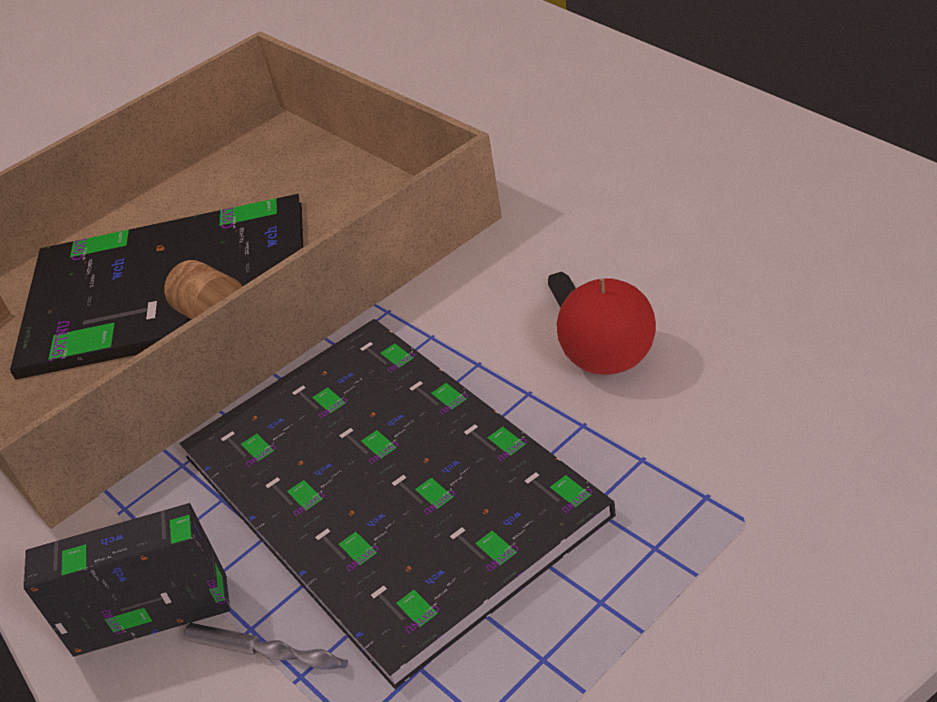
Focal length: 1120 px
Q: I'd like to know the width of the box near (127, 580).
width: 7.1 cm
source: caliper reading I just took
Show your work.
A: True span ≈ 7.1 cm (from the question)
There's nothing to calculate: the width is 7.1 cm.
